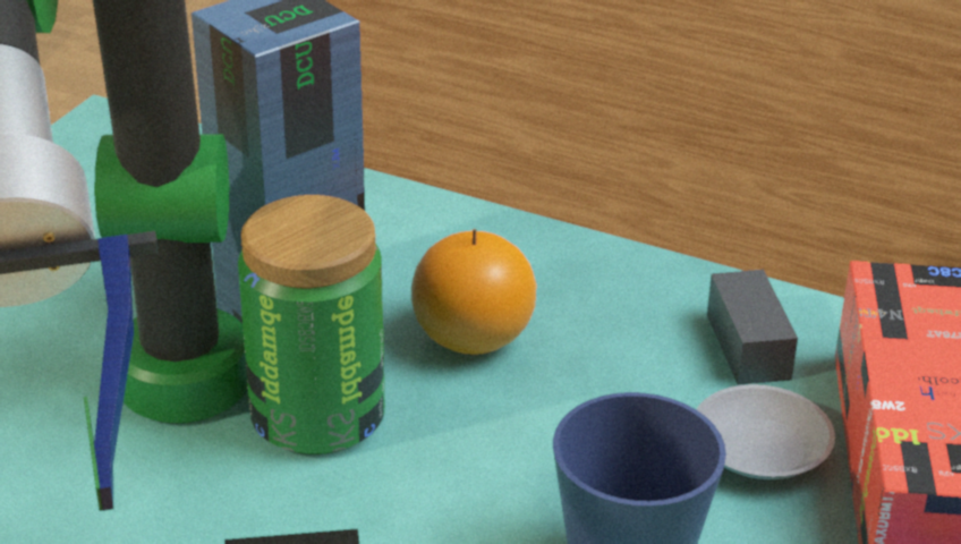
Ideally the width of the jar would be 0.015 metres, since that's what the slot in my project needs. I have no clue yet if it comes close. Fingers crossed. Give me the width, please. approx. 0.074 metres
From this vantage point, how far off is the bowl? approx. 0.982 metres
